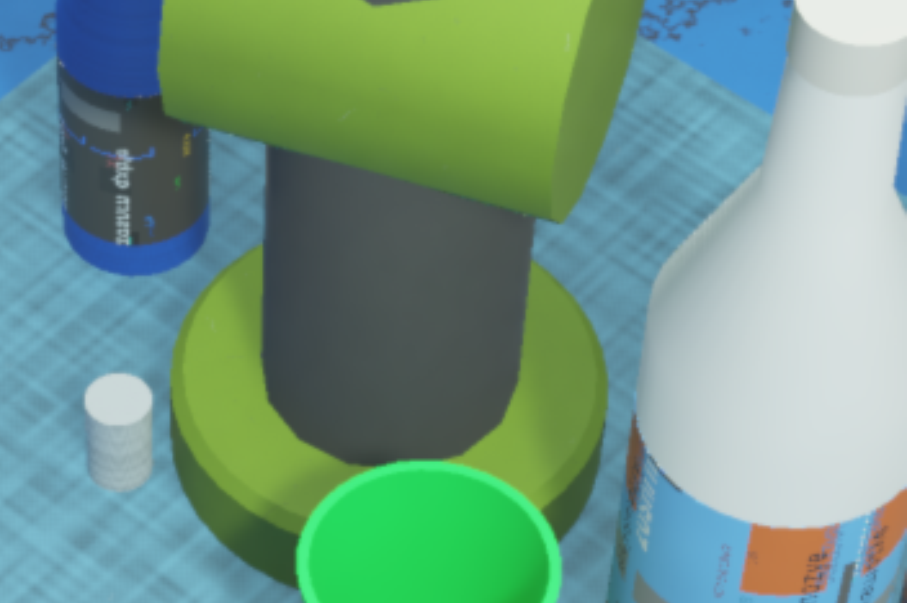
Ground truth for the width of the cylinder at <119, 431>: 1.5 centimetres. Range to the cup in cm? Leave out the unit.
86.4
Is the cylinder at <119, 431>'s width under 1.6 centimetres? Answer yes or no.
yes
